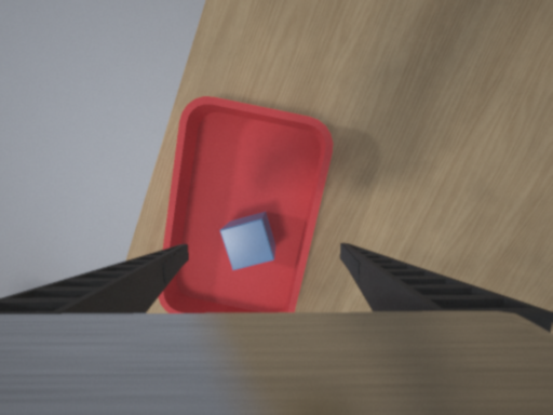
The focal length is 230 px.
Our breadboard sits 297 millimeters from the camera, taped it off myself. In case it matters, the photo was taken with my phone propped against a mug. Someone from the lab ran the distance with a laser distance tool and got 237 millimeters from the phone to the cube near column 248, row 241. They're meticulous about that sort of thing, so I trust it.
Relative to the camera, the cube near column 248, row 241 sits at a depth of 237 millimeters.
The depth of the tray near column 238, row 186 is 275 millimeters.
